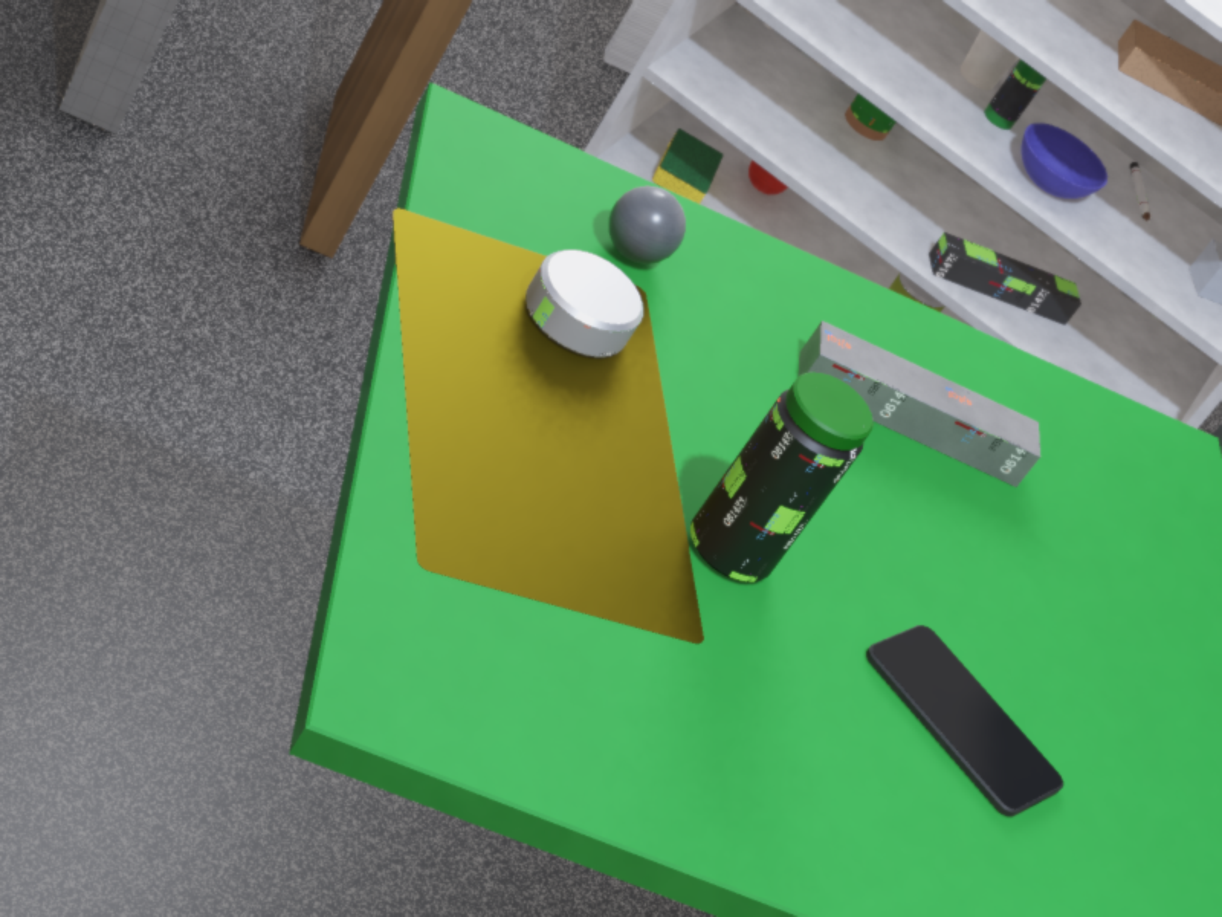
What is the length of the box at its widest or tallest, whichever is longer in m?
0.2 meters.
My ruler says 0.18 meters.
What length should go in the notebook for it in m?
0.18 meters.
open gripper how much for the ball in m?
0.05 meters.
